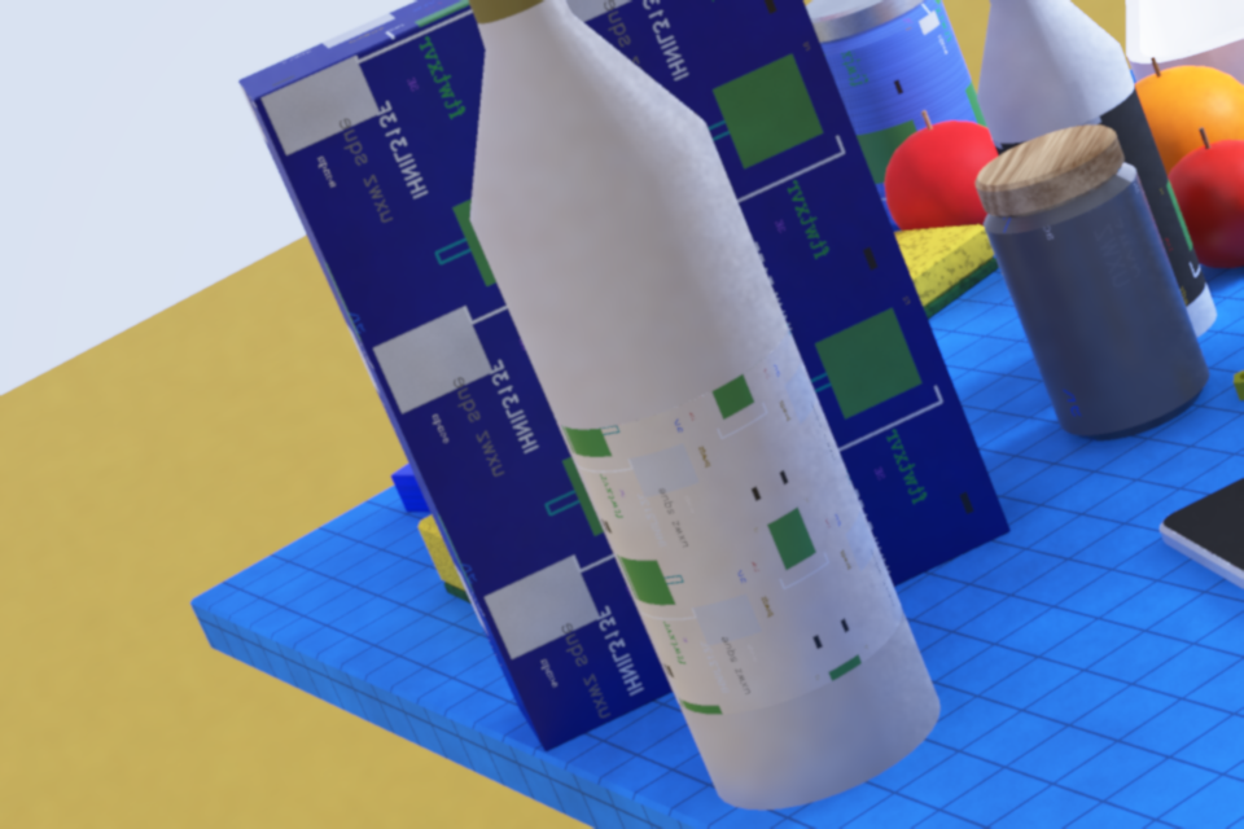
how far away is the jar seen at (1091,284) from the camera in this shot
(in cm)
134.6

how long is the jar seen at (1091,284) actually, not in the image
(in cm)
13.1

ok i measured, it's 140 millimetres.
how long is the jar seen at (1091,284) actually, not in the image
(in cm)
14

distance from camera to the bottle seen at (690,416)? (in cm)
120.5

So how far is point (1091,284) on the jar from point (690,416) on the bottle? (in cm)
30.3

